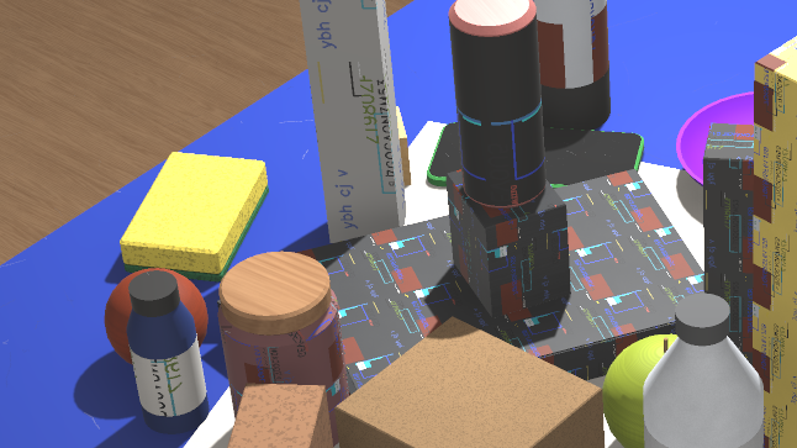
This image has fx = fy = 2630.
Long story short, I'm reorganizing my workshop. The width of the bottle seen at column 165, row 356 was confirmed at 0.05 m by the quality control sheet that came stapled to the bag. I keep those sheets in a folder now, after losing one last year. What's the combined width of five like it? 0.25 m
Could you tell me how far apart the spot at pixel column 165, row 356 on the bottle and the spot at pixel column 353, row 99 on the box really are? roughly 0.28 m
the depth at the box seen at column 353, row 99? roughly 2.11 m
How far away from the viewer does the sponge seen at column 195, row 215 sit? roughly 2.2 m
